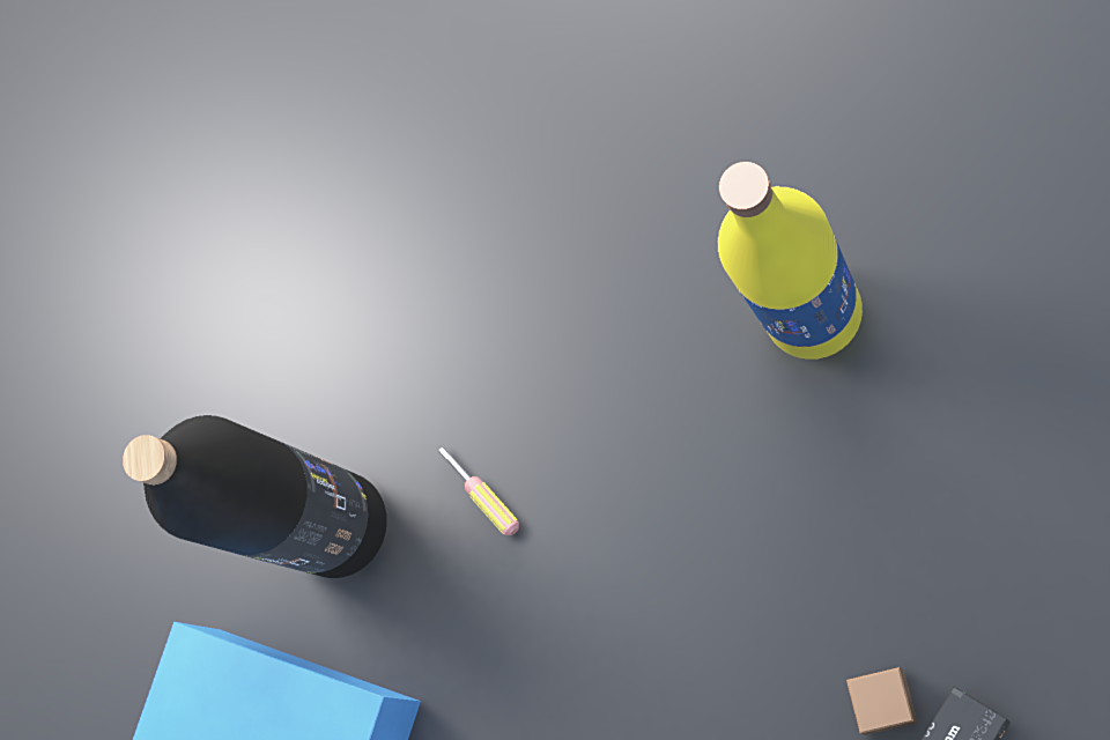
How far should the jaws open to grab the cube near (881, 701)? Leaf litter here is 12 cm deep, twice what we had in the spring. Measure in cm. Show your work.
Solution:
Distance: about 120.0 cm
Endpoints: (853, 708), (909, 694)
Size in pixels = sqrt((909 - 853)^2 + (708 - 694)^2) = 58 px
Focal length: about 1700 px
True size = distance * size in pixels / focal length = 120.0 * 58 / 1700 = 4.1 cm
